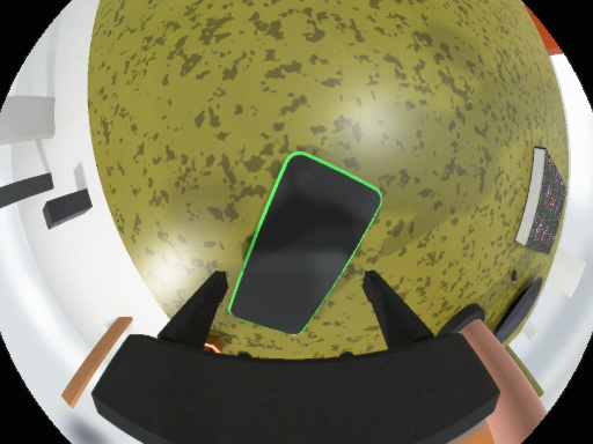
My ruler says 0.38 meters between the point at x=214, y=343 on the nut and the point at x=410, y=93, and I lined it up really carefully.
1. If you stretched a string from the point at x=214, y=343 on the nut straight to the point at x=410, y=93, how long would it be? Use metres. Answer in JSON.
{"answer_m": 0.38}
